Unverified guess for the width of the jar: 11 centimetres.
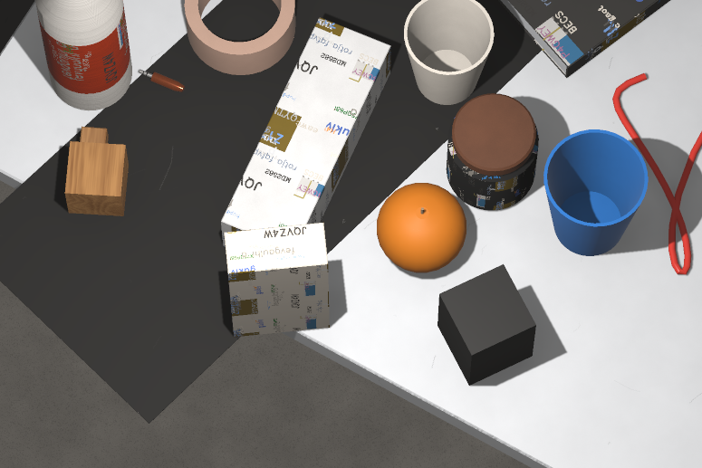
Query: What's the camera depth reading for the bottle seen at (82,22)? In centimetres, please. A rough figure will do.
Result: Somewhere near 338 centimetres.
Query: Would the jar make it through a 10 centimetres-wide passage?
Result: Yes
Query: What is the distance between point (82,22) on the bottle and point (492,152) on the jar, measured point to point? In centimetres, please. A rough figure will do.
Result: I get 38 centimetres.
